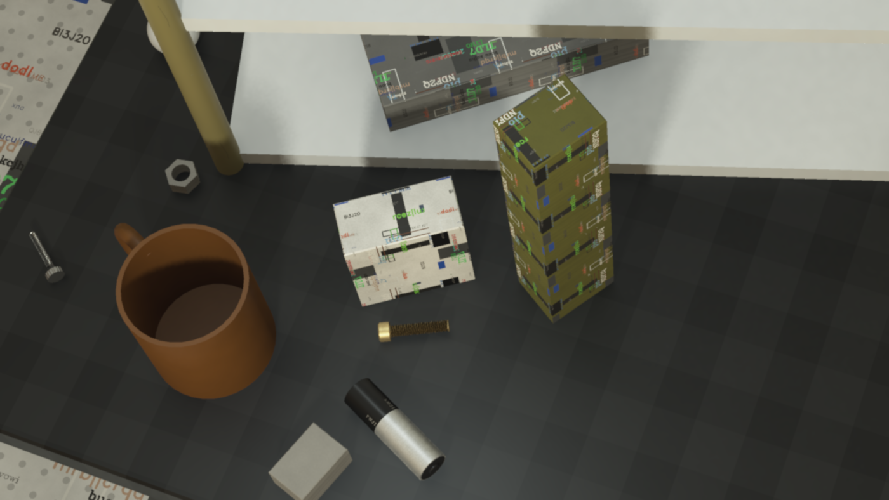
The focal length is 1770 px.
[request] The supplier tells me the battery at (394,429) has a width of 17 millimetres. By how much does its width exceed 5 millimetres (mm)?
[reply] That would be 12 millimetres.
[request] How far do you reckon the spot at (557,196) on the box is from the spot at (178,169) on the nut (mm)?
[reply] 269 millimetres
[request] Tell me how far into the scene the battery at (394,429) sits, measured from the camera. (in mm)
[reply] Depth: 894 millimetres.
